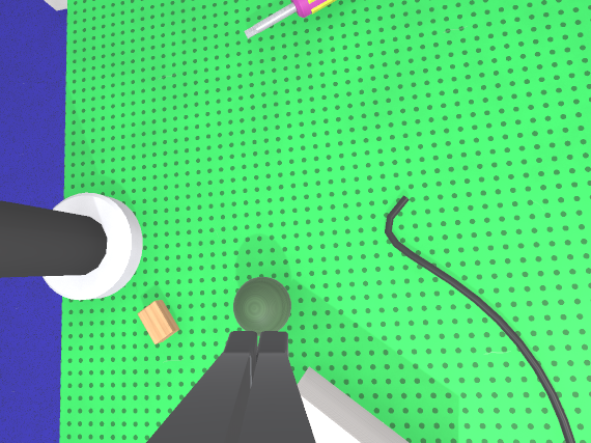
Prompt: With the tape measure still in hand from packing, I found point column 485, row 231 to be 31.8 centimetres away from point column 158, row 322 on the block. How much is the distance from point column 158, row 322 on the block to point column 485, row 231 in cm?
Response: 31.8

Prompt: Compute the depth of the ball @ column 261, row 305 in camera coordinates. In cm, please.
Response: 35.1

